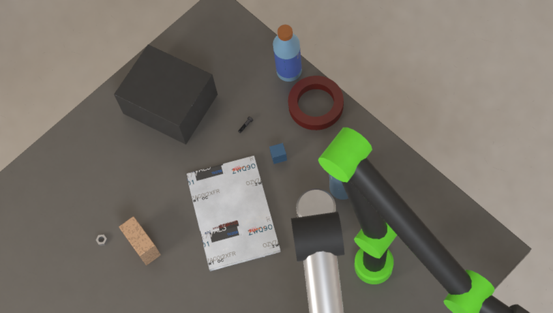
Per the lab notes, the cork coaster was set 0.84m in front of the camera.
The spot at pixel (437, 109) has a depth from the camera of 2.87m.
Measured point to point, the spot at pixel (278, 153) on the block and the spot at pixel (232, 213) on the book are 0.15m apart.
